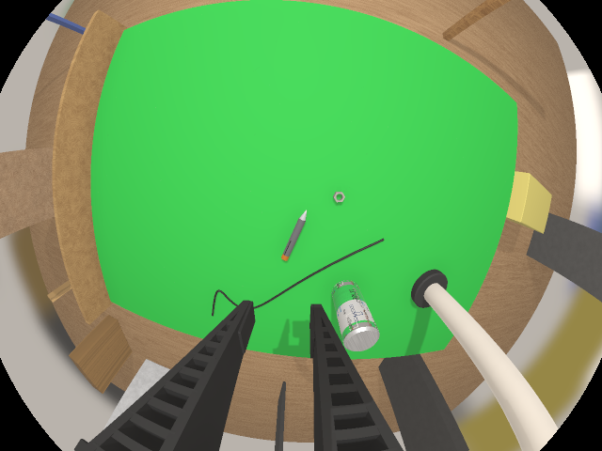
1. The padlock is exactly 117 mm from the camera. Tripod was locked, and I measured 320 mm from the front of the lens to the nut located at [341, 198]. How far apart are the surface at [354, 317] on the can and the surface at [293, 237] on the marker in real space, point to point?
Approximately 156 mm.
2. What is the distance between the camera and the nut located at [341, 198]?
320 mm.
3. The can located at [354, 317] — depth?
Approximately 264 mm.
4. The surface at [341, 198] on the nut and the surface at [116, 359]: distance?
Approximately 2869 mm.
